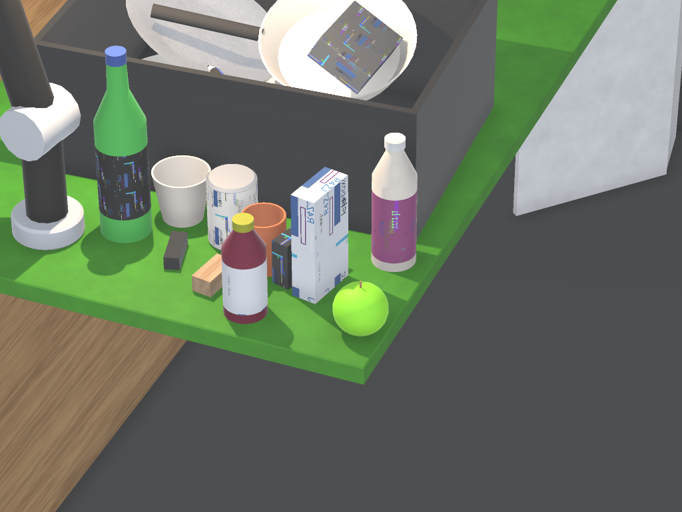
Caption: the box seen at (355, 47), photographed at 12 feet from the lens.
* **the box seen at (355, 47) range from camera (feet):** 12
